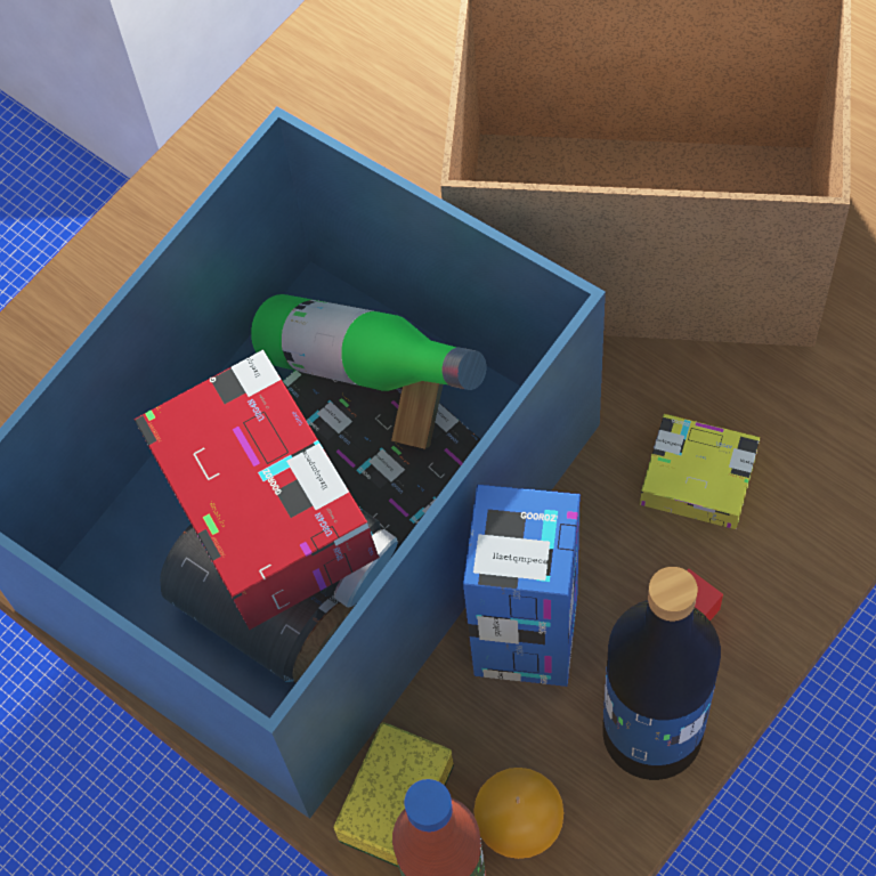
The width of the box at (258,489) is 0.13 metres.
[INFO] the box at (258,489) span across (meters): 0.13
